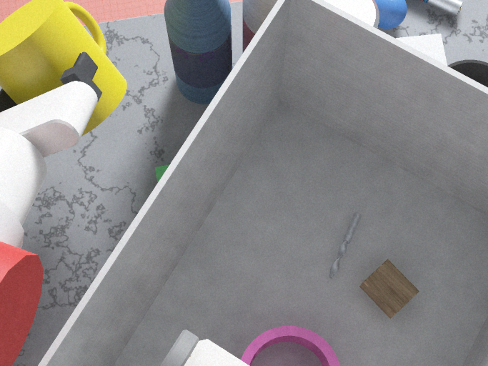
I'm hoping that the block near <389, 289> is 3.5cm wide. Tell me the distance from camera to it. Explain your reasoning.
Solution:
Actual size: about 4.2 cm
Opposite edges: (373, 272), (404, 304)
Size in the image = sqrt((404 - 373)^2 + (304 - 272)^2) = 45 px
Focal length: about 800 px
Depth = focal length * actual size / size in the image = 800 * 4.2 / 45 = 74.7 cm
